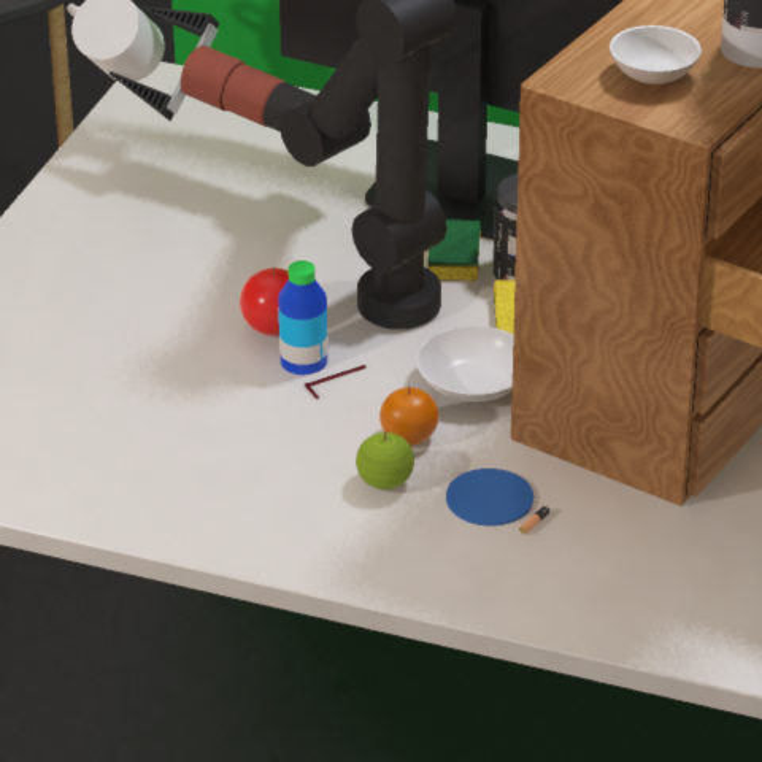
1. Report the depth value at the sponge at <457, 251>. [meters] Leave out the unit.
3.43
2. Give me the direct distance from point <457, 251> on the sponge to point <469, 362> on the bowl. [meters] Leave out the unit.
0.2
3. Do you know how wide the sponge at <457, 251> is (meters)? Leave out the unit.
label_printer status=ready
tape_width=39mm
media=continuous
0.06
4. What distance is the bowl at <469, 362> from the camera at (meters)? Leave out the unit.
3.29
